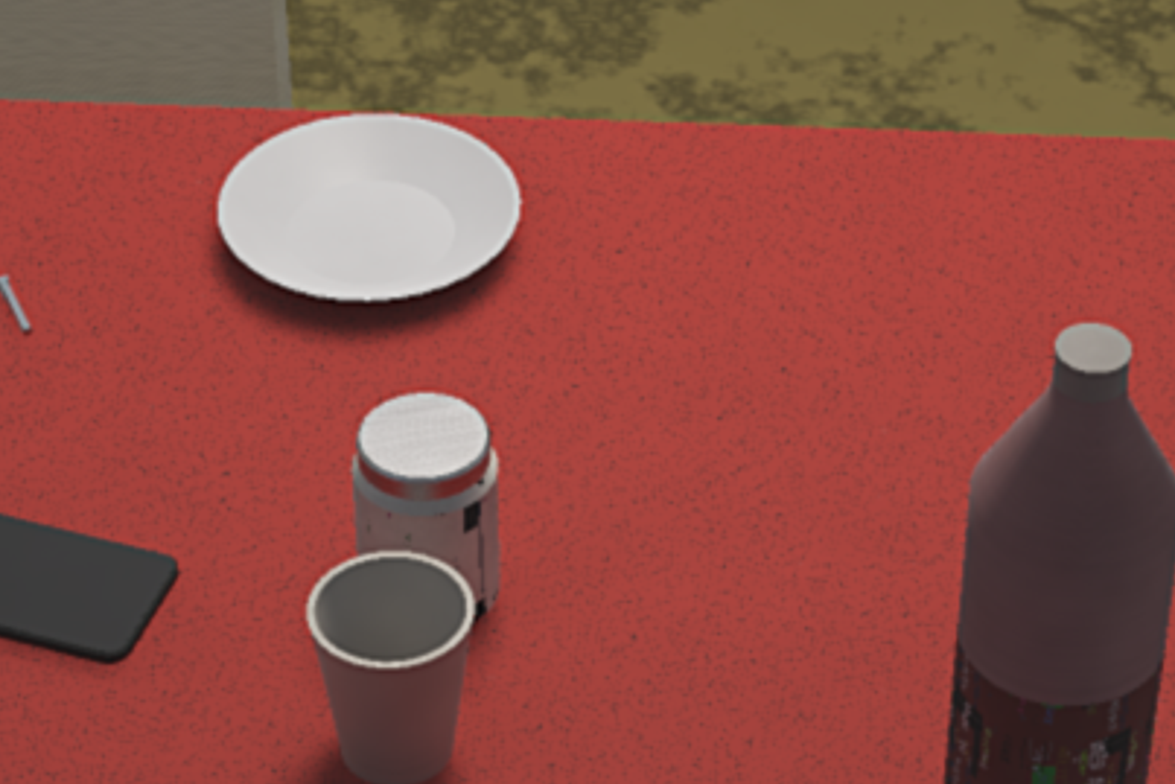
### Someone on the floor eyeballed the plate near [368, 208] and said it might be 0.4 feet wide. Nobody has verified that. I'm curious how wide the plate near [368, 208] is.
0.5 feet.

